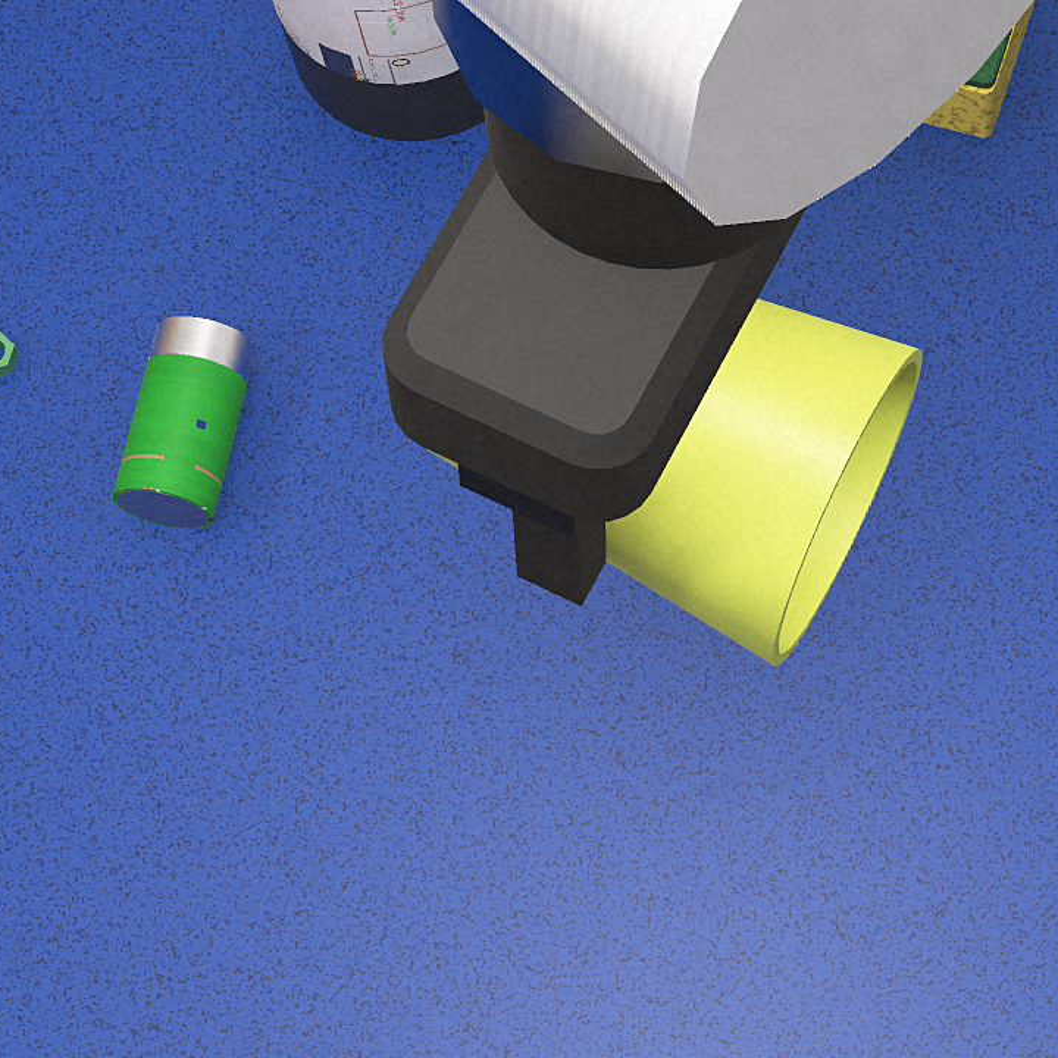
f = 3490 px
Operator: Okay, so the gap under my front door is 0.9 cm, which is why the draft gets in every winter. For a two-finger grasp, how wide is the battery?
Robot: about 3.2 cm
